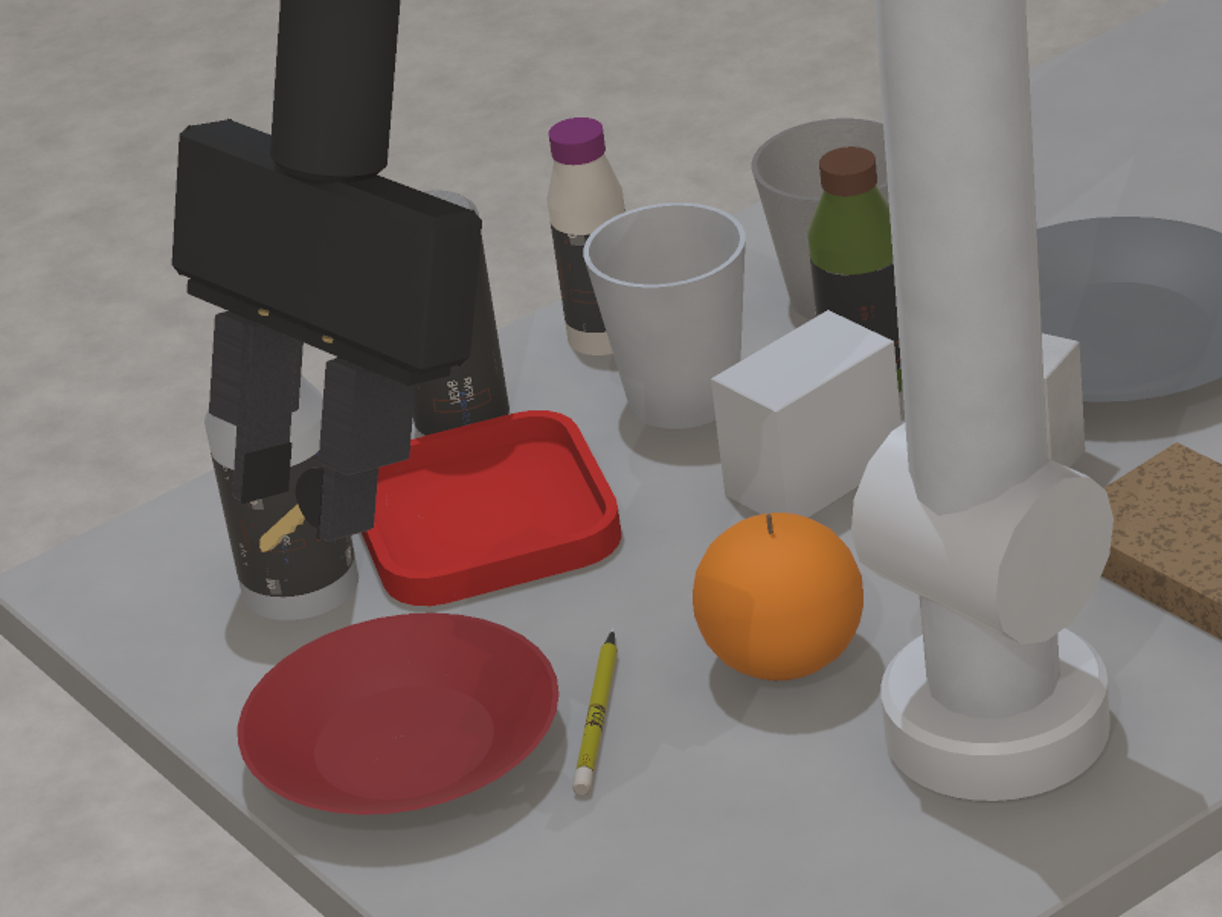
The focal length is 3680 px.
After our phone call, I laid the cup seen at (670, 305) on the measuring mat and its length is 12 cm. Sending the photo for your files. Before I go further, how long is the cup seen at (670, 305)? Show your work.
Physical size = 12.0 cm (from the question)
There's nothing to calculate: the length is 12.0 cm.
